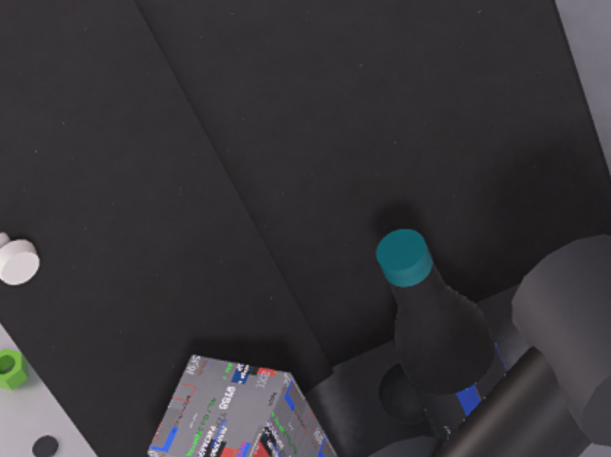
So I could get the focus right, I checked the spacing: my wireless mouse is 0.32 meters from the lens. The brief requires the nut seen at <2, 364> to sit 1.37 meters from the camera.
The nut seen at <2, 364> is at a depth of 1.7 meters.
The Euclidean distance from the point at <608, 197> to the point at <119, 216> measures 0.36 meters.
